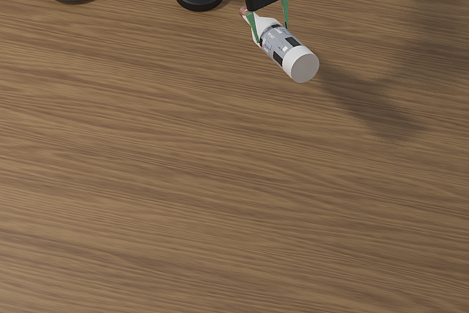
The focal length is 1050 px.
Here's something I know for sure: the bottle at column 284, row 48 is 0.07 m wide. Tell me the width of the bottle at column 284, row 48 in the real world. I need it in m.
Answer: 0.07
